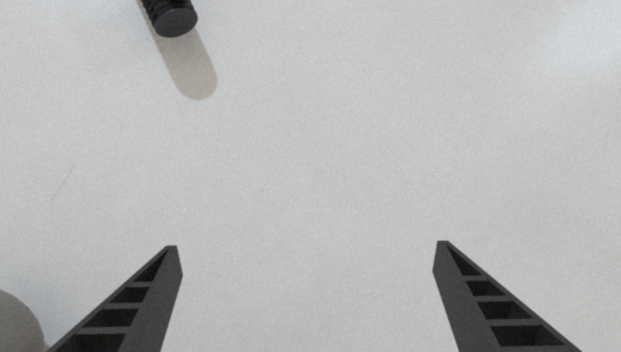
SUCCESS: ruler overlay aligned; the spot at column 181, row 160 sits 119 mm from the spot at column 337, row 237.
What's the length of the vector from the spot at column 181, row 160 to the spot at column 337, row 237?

119 mm

